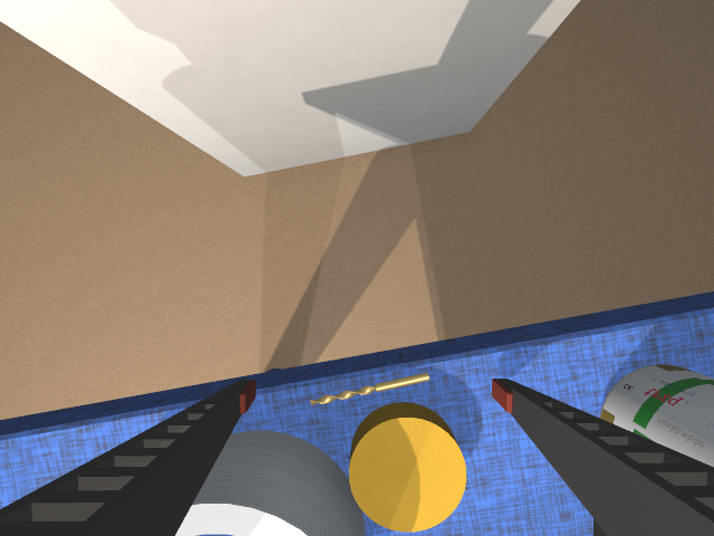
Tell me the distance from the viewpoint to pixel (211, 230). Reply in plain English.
Its depth is about 33.5 inches.

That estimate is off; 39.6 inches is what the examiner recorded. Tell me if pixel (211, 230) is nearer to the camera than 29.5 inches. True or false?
False.

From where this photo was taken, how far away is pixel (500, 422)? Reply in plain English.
7.5 inches from the camera.

